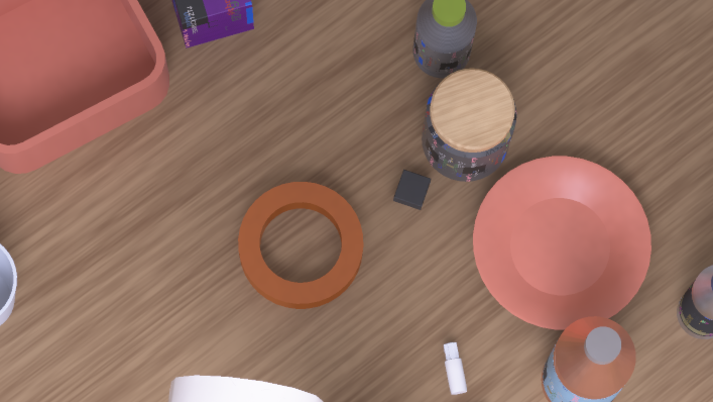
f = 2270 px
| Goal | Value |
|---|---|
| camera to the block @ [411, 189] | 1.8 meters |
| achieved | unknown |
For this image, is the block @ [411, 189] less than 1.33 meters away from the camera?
No.
